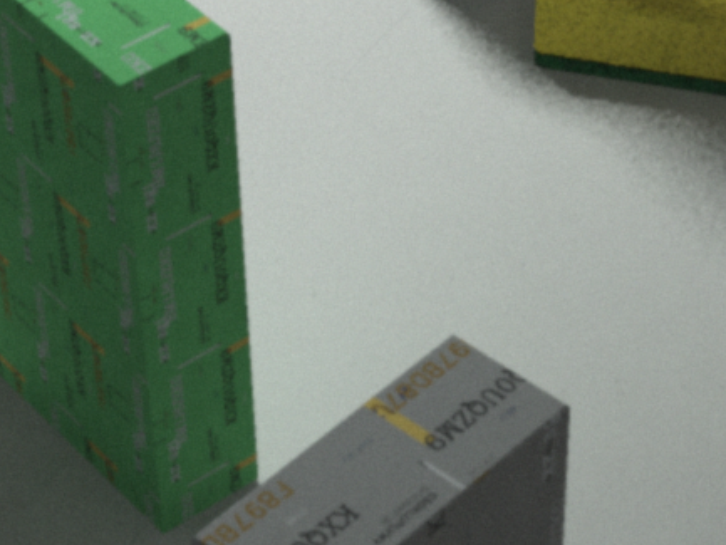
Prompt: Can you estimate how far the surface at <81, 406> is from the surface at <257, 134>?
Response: 0.17 meters

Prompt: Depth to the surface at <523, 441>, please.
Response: 0.65 meters

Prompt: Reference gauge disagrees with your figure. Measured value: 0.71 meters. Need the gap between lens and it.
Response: 0.71 meters

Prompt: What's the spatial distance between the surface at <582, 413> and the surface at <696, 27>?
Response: 0.18 meters

